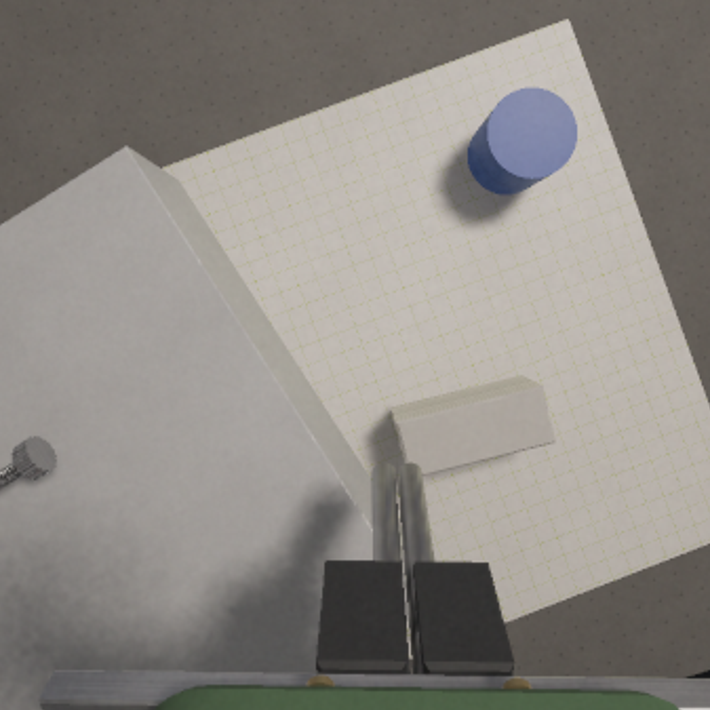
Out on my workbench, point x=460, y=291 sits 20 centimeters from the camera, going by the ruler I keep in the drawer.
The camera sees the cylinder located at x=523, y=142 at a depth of 16.5 centimeters.
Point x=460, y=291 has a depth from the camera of 20 centimeters.
